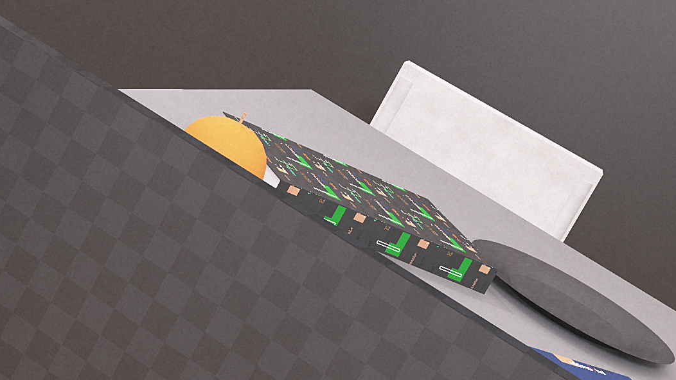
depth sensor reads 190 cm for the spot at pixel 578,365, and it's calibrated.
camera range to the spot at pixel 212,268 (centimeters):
145.2
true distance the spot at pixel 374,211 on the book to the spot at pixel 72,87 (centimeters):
95.4
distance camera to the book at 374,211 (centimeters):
239.4
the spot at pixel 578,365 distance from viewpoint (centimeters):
190
